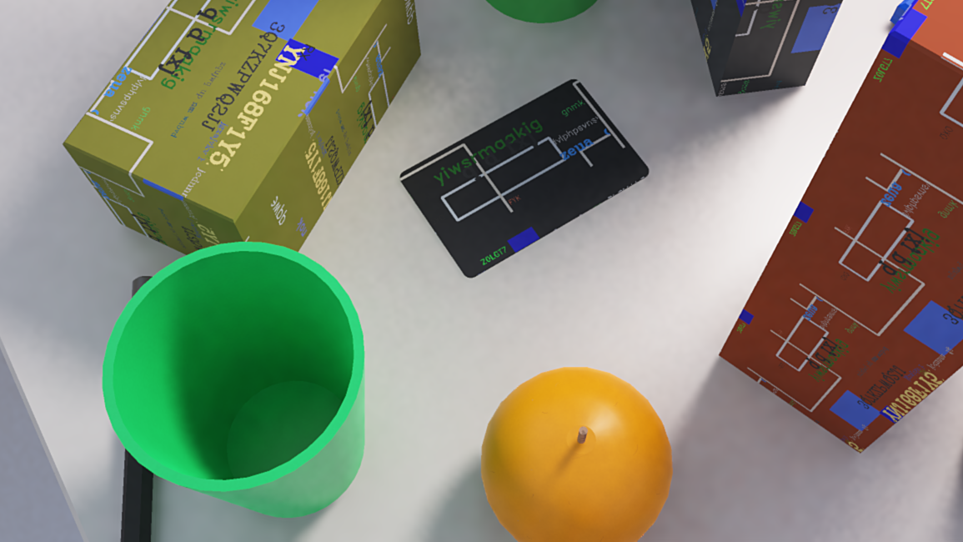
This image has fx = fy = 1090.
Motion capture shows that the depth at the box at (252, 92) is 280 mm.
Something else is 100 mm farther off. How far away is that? 380 mm
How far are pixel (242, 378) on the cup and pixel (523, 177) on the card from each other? 100 mm
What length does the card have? 64 mm
